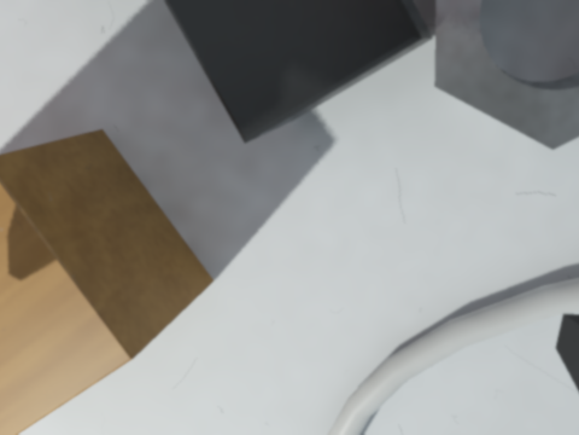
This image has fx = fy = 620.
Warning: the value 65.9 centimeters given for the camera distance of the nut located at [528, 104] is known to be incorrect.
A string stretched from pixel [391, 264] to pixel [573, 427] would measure 5.3 centimeters.
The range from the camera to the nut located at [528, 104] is 10.6 centimeters.
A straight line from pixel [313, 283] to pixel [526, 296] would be 4.6 centimeters long.
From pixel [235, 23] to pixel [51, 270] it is 5.7 centimeters.
